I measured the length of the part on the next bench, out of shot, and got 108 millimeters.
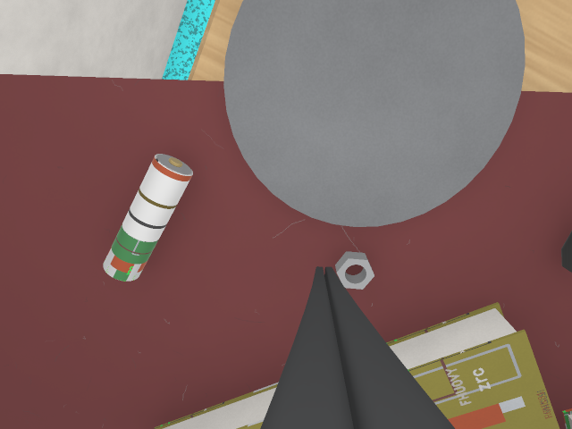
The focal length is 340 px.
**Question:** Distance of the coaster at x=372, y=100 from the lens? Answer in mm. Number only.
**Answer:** 115

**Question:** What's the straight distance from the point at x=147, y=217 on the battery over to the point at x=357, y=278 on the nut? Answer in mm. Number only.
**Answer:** 83

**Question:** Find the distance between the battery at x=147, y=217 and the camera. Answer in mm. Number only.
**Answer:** 122

